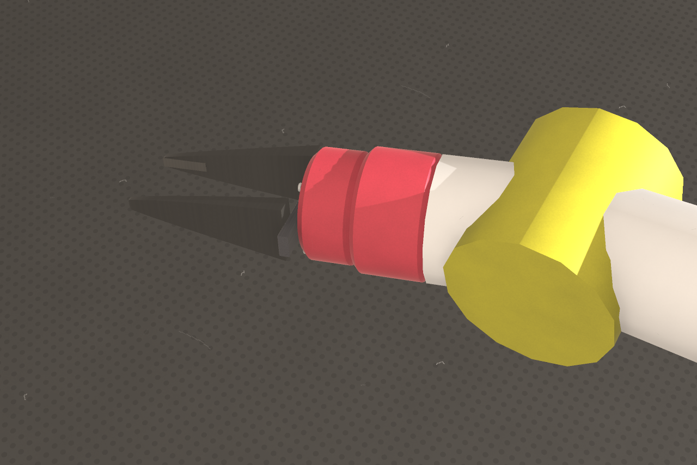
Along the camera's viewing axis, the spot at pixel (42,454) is 757 mm out.
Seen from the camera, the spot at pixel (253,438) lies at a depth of 763 mm.
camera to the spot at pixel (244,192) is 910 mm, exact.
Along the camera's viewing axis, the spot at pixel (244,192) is 910 mm out.
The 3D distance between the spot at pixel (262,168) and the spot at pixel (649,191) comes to 224 mm.
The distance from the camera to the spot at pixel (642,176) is 503 mm.
